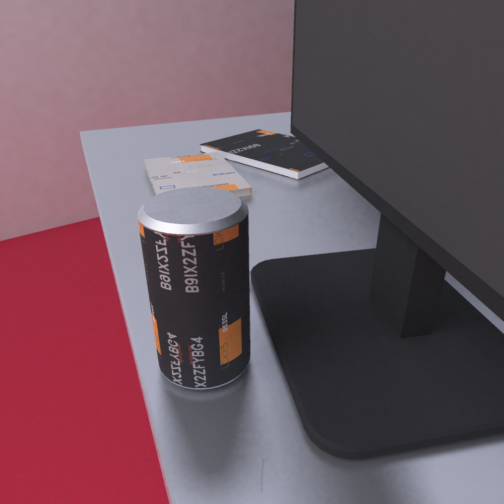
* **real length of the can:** 13.2 centimeters
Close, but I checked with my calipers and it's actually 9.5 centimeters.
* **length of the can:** 9.5 centimeters
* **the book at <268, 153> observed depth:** 53.2 centimeters
